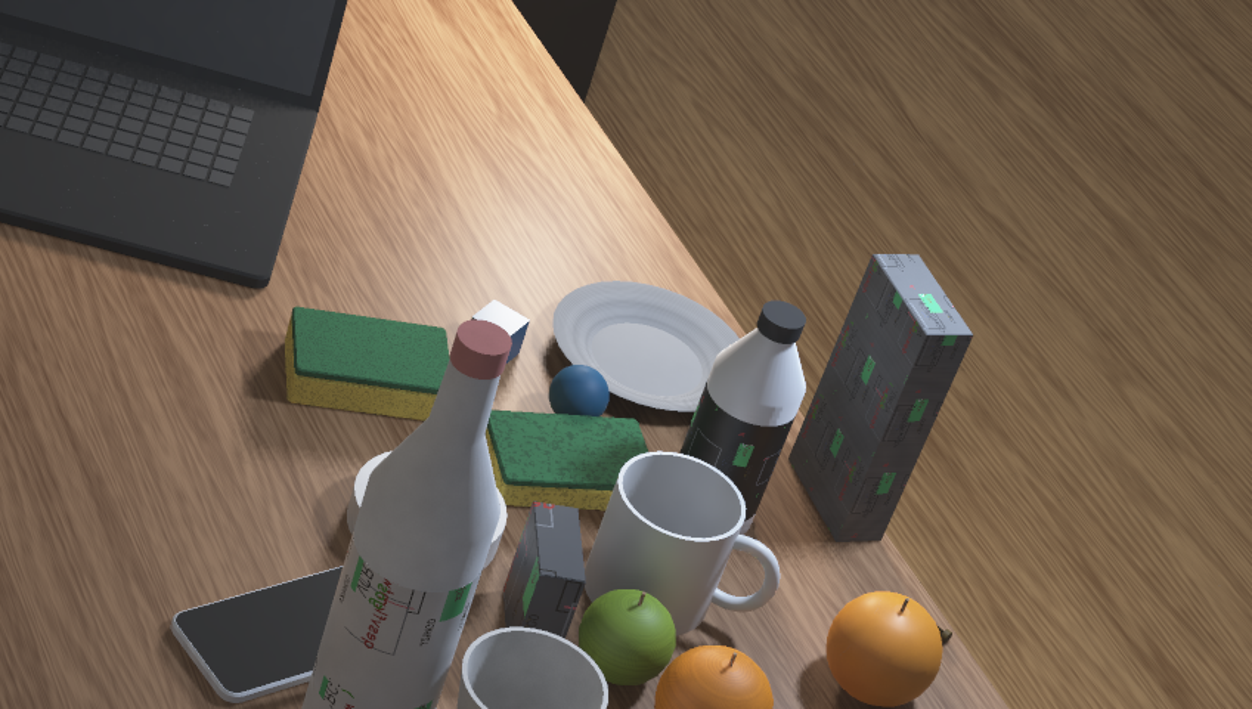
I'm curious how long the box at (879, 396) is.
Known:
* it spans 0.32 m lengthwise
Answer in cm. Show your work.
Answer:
Physical size ≈ 32.0 cm, as given
There's nothing to calculate: the length is 32.0 cm.
